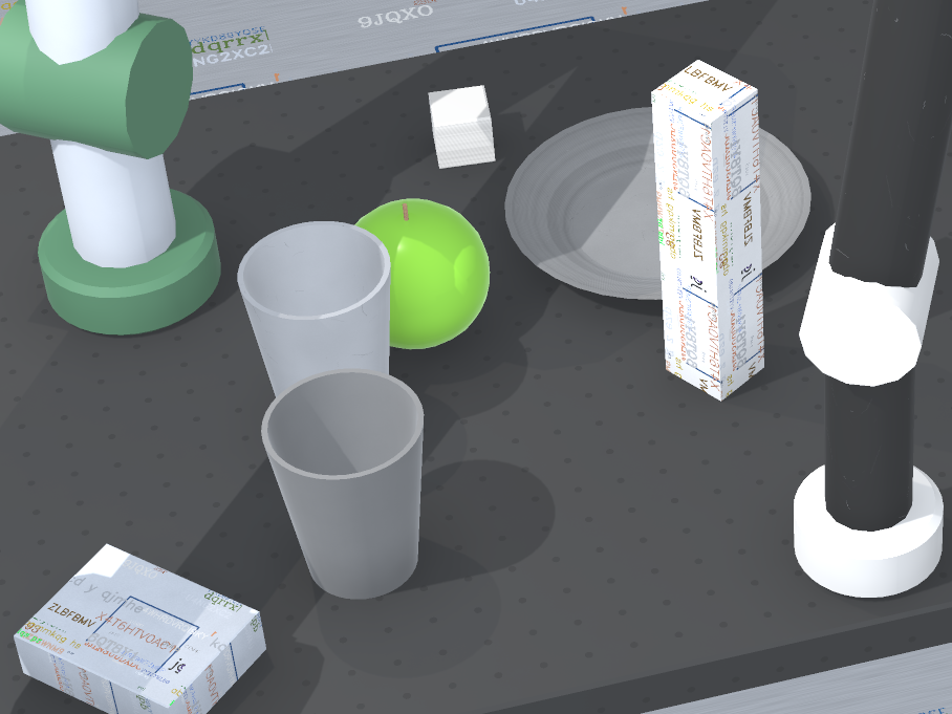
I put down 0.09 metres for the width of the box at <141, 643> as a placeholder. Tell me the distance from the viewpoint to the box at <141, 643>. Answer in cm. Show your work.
Physical size ≈ 10.2 cm
Edges: (51, 599), (232, 685)
Size in pixels = √((232 − 51)² + (685 − 599)²) = 200 px
Focal length ≈ 3050 px
Depth = focal length × physical size ÷ size in pixels = 3050 × 10.2 ÷ 200 = 155.5 cm
